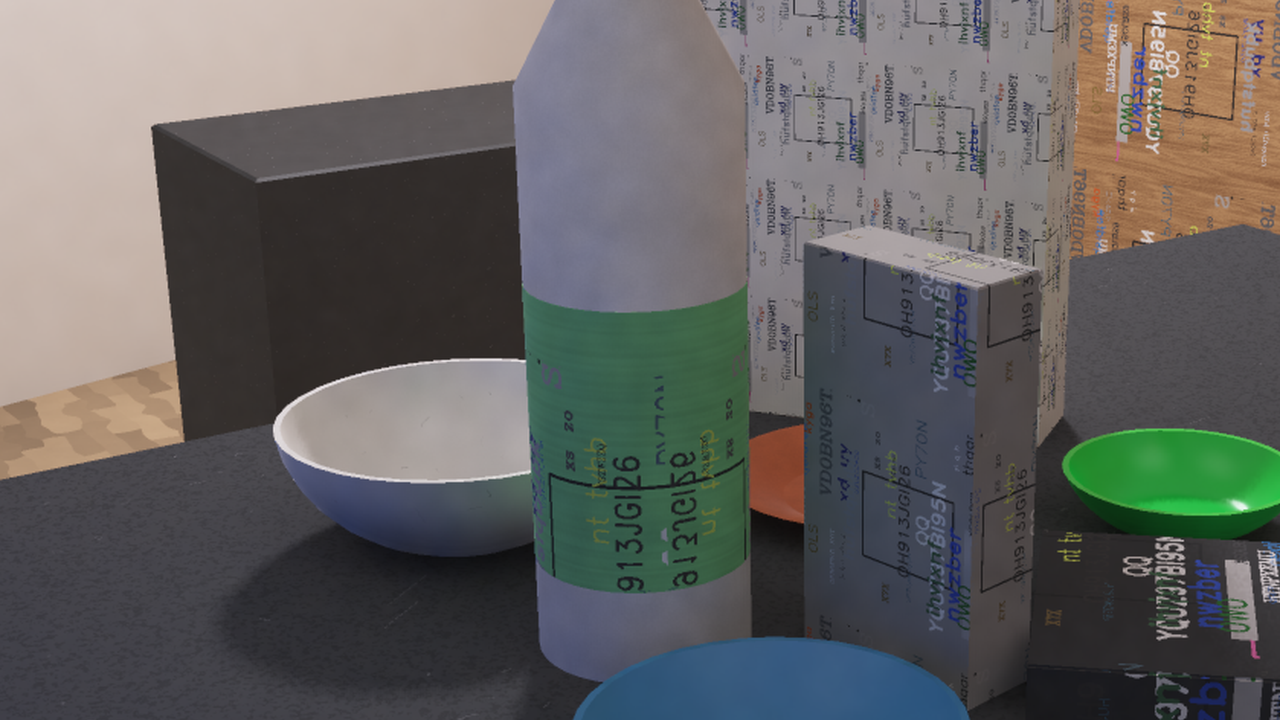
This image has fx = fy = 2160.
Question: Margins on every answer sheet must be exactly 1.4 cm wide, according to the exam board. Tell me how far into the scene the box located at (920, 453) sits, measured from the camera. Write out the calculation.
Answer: True size ≈ 16.8 cm
Endpoints: (923, 240), (923, 668)
Size in the image = 668 − 240 = 428 px
Depth = focal length × true size ÷ size in the image = 2160 × 16.8 ÷ 428 = 84.8 cm
